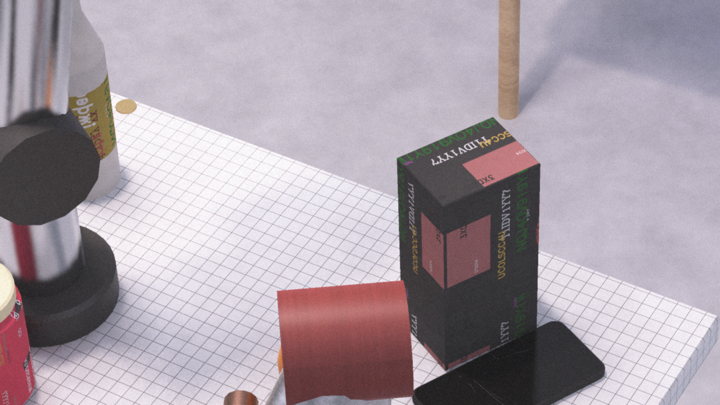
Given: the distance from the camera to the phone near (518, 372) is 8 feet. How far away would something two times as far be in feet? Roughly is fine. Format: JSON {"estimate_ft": 16}
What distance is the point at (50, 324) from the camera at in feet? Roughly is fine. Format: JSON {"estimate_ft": 8}
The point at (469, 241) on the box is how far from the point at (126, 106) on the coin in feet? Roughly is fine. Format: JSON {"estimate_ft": 2}
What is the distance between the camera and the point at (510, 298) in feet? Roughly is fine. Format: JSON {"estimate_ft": 8}
